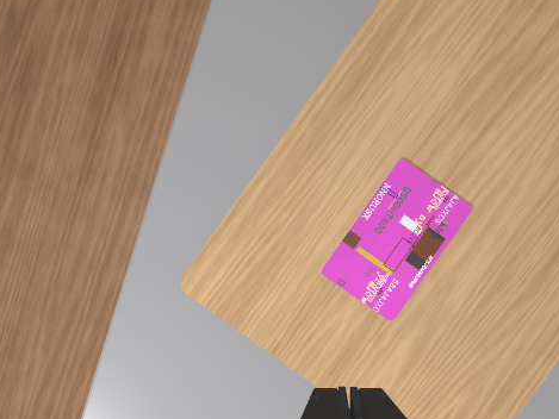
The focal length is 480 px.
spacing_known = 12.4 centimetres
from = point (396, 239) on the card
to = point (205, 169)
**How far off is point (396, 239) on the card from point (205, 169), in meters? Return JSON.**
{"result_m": 0.124}

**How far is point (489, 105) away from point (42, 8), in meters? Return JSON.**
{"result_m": 1.012}

